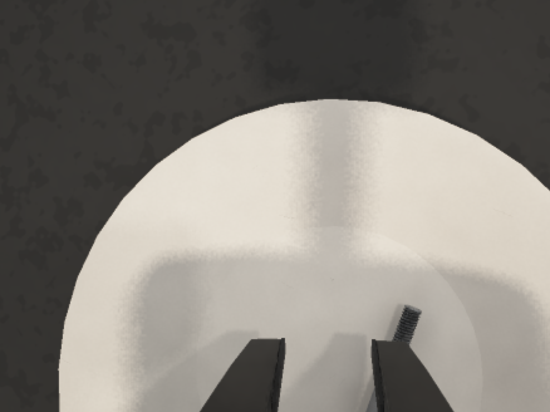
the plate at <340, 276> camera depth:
14 cm
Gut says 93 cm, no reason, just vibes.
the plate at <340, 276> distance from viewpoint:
14 cm
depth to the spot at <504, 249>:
12 cm
